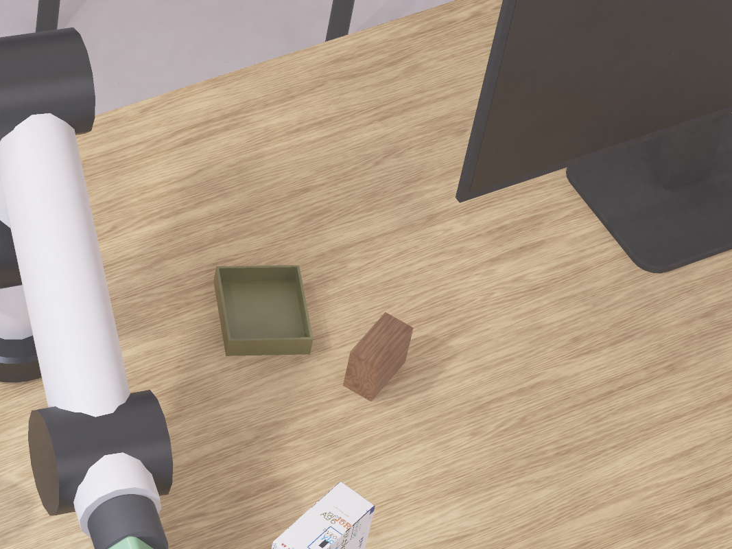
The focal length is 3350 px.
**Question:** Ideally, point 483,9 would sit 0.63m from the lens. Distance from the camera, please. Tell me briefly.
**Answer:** Its depth is about 3.59m.

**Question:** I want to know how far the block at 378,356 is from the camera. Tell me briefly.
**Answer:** 3.17m.

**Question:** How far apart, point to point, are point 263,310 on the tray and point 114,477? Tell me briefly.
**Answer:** Approximately 0.4m.

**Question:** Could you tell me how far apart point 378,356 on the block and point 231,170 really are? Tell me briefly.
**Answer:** I'd say 0.31m.

